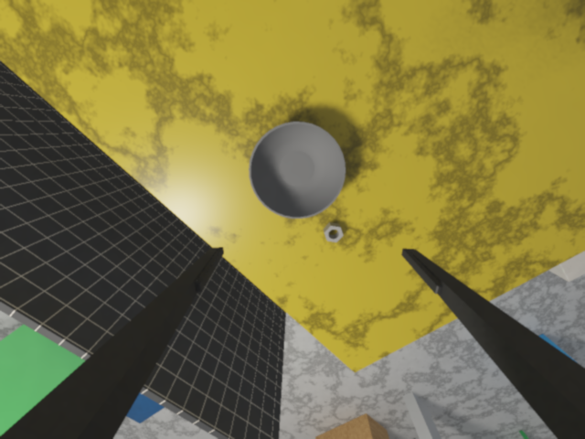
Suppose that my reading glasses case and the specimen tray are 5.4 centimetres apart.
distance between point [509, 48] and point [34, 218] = 93.4 centimetres
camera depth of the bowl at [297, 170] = 40.3 centimetres
